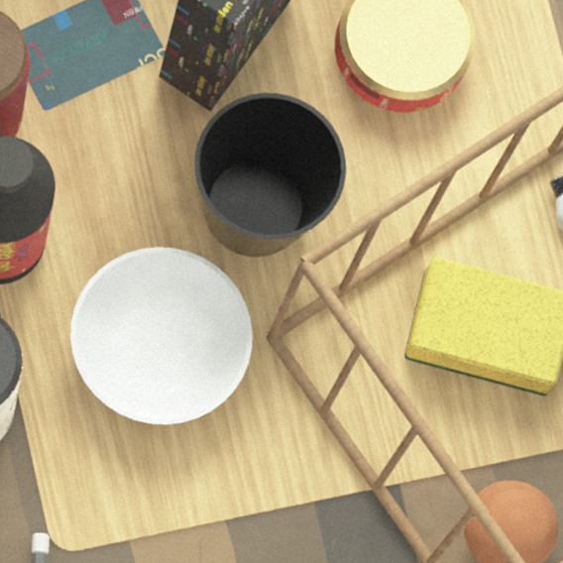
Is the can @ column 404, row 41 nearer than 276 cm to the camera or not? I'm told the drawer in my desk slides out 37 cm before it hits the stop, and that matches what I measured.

yes

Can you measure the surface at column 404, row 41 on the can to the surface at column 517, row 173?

approx. 11 cm

